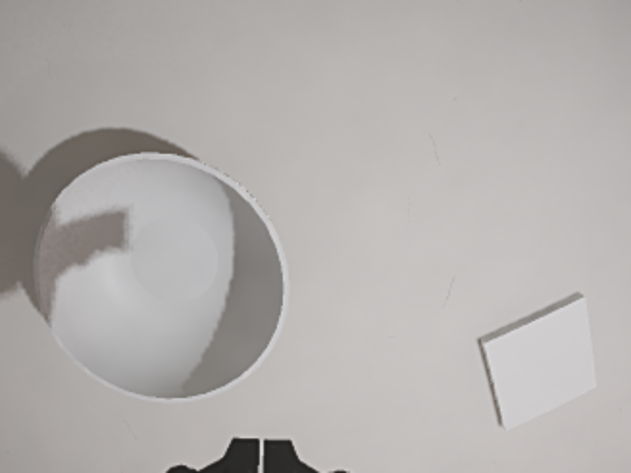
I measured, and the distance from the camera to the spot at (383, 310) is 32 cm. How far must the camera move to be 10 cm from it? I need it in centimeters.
Going by the figure you gave, it's 22 cm.
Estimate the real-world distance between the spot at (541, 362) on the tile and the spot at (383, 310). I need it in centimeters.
I get 12.9 cm.
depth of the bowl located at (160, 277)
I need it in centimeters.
30 cm.
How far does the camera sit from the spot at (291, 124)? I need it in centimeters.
That's 28.7 cm.
